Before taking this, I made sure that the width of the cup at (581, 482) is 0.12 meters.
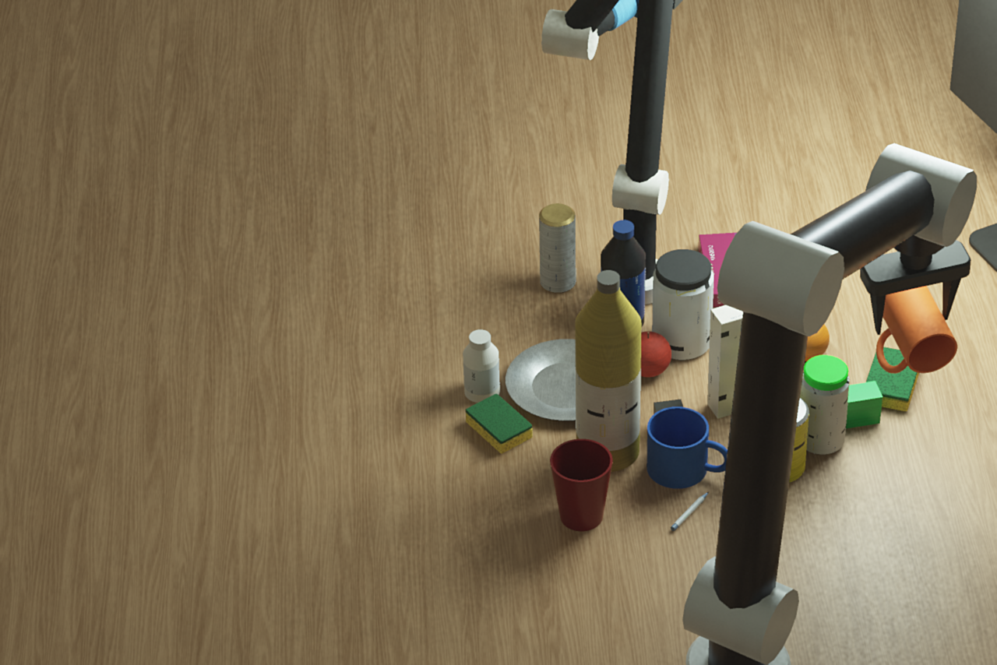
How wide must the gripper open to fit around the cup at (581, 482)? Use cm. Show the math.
True span = 12.0 cm (as stated)
No estimate is needed, so the answer is 12.0 cm.
